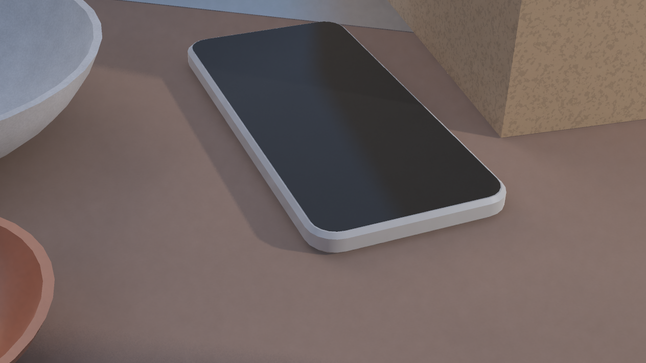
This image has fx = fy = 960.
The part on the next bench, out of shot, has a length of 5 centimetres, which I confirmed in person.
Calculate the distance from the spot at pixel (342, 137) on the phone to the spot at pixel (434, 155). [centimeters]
3 centimetres

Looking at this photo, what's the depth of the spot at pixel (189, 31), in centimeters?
43 centimetres

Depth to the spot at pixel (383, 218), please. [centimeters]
30 centimetres

